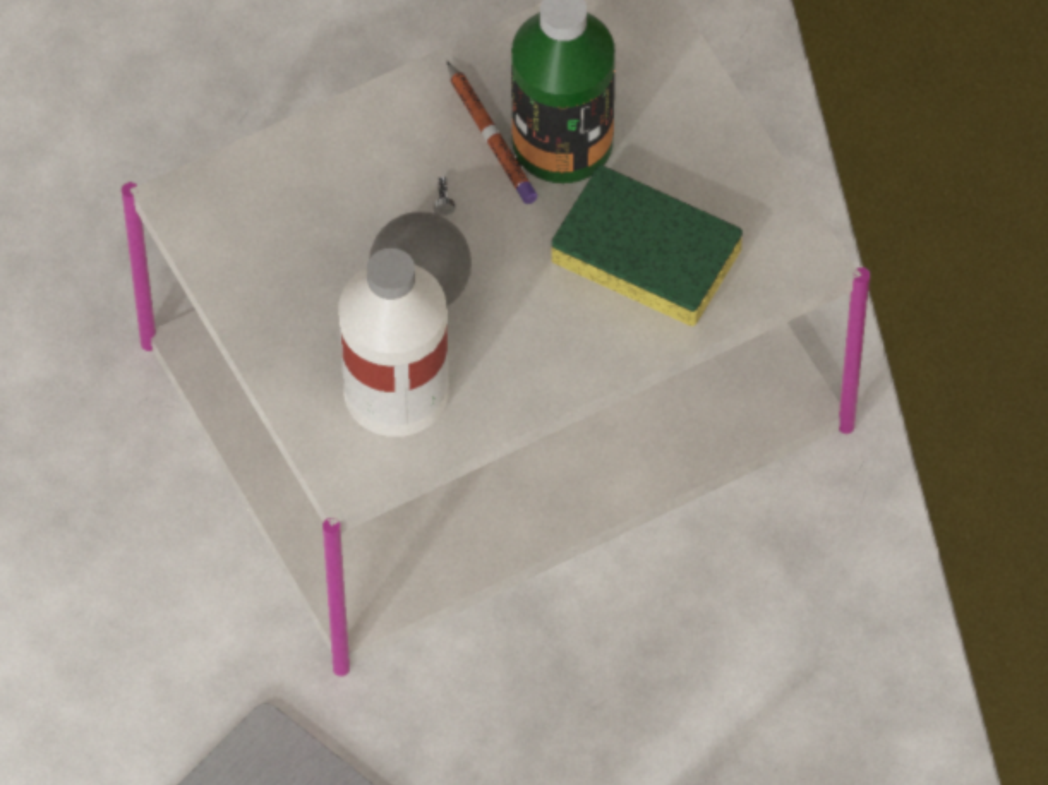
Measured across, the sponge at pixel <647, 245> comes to 0.07 m.
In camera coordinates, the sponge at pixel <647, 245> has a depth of 3.68 m.
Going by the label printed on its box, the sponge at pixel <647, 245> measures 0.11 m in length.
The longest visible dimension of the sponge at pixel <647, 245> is 0.11 m.
